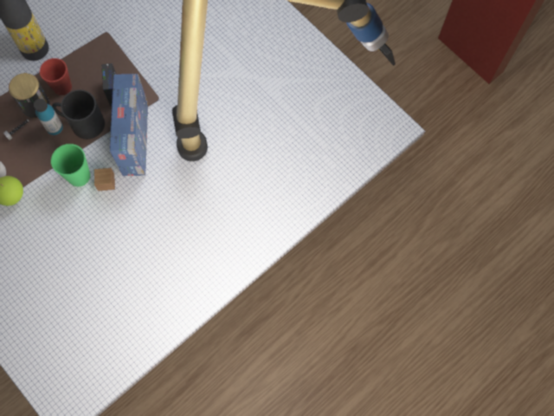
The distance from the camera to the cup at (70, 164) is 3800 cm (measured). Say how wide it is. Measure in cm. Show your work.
3800 cm can't be right, so I'll go by the picture.
Distance from the camera ≈ 181.7 cm
Edges: (57, 148), (88, 180)
Span in the image = √((88 − 57)² + (180 − 148)²) = 45 px
Focal length ≈ 740 px
Physical span = distance from the camera × span in the image / focal length = 181.7 × 45 / 740 = 11.0 cm
